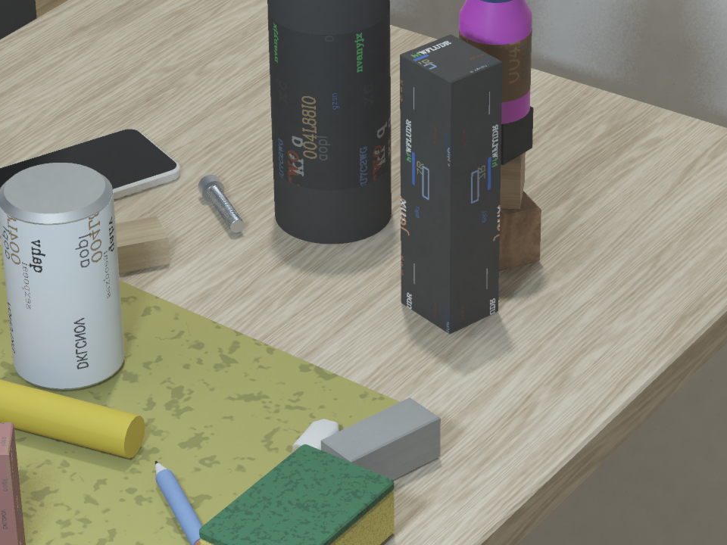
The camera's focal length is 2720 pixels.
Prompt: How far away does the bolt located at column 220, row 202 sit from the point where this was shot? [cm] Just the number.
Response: 176

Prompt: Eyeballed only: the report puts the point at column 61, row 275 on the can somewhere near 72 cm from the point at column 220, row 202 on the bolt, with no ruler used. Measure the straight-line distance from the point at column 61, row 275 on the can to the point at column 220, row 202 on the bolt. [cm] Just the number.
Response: 23

